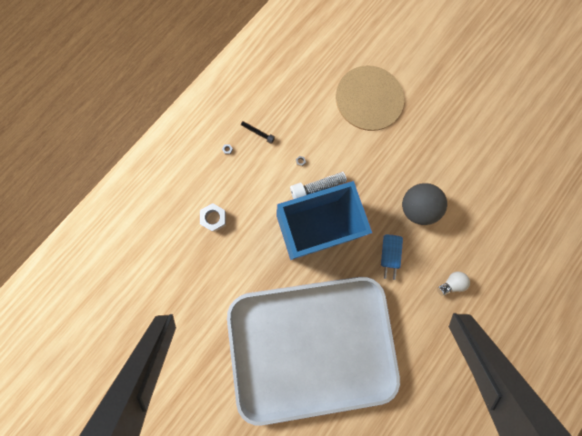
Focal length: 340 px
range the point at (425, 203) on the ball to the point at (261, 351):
0.283 m
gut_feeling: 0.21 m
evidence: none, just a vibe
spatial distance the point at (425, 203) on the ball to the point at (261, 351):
0.283 m
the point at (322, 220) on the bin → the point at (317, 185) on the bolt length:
0.048 m
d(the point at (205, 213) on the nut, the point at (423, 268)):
0.307 m
